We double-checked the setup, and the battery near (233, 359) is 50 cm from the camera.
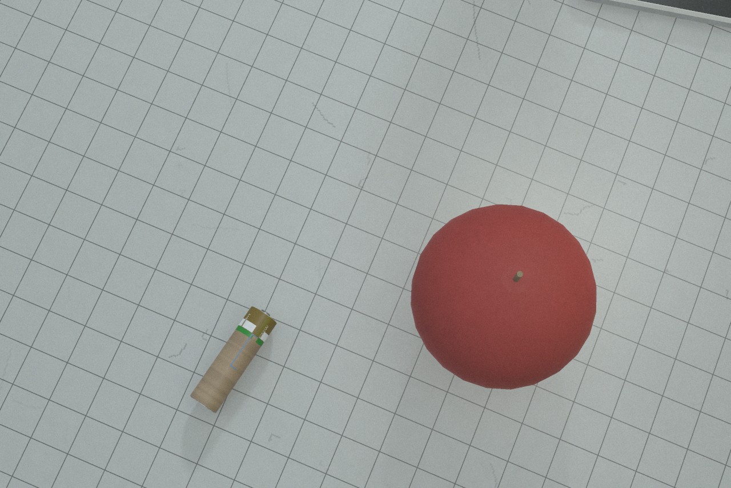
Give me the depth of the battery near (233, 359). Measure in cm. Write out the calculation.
Depth = 50.0 cm, as given
So the depth is 50.0 cm.
